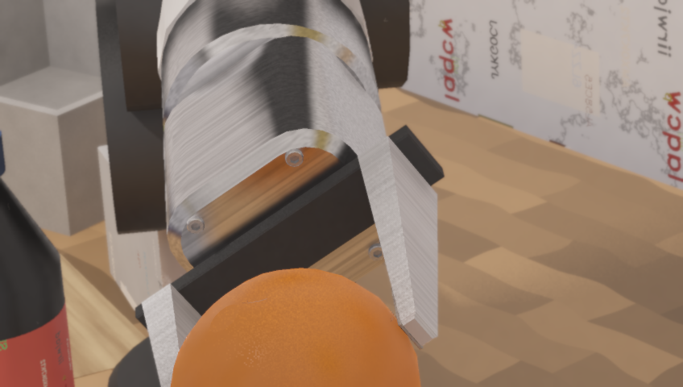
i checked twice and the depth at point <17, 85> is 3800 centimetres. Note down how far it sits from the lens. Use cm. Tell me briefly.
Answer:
I think there's been a mix-up: it looks like 131.1 centimetres, not 3800 centimetres.
